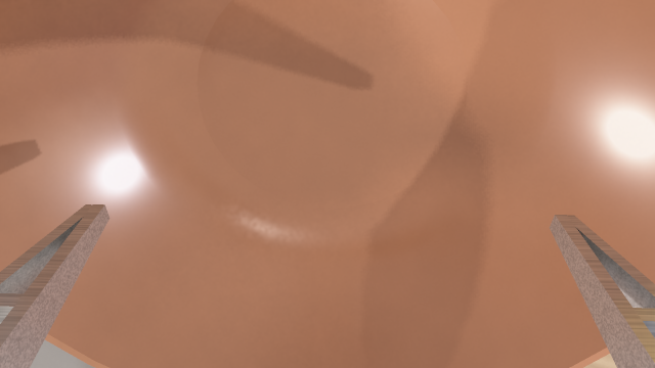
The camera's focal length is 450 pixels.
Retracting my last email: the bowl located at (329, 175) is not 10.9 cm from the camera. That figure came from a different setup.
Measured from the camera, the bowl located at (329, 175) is 14.6 cm away.
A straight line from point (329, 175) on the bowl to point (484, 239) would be 5.4 cm long.
